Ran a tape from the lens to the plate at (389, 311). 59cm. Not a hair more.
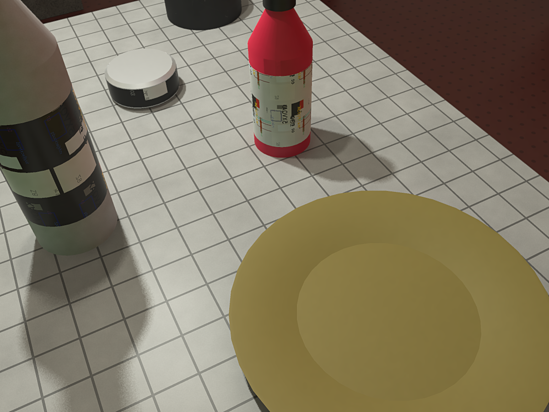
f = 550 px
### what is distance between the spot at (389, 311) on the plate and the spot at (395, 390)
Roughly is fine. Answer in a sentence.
I get 9cm.

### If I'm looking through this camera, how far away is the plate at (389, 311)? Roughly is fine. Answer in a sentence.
It's 59cm away.

